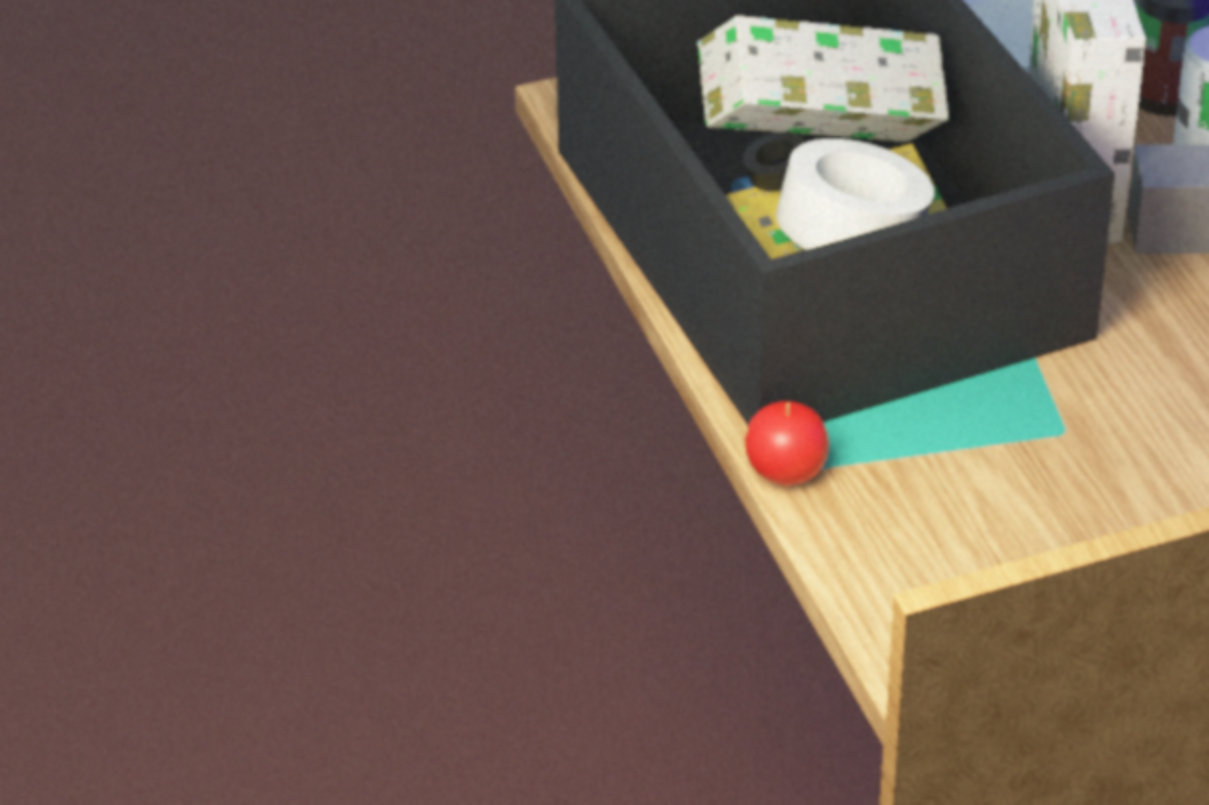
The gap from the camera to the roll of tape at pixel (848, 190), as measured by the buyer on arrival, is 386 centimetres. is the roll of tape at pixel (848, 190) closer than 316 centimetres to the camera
No

